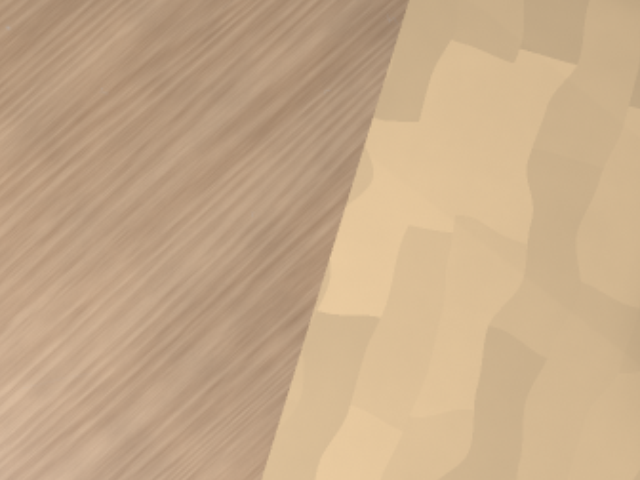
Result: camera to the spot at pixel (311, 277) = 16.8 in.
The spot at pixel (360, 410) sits 16 in from the camera.
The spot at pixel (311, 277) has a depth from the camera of 16.8 in.
